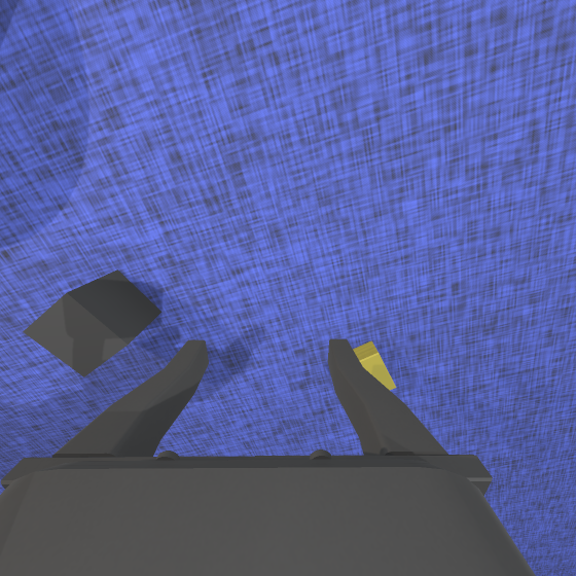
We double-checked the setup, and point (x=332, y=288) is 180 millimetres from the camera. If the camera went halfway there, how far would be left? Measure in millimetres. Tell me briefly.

Going by the figure you gave, it's 90 millimetres.

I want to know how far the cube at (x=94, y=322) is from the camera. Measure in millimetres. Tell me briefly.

The camera sees the cube at (x=94, y=322) at a depth of 140 millimetres.

